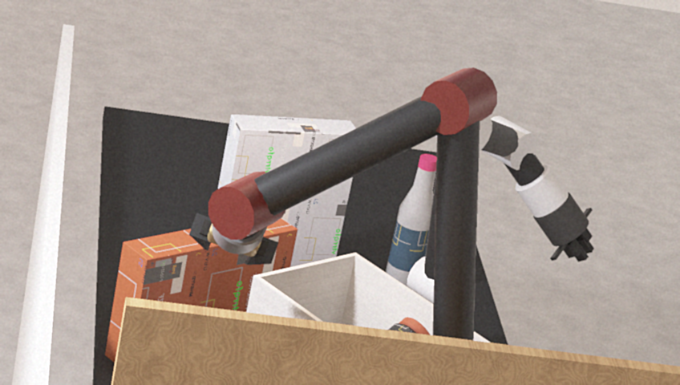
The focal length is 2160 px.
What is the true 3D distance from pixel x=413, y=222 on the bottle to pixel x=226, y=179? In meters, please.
0.33 m.
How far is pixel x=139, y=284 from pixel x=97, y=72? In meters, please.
3.36 m.
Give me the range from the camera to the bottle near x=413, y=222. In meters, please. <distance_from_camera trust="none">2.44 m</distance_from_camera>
3.48 m.
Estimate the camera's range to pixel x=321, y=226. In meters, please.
3.41 m.
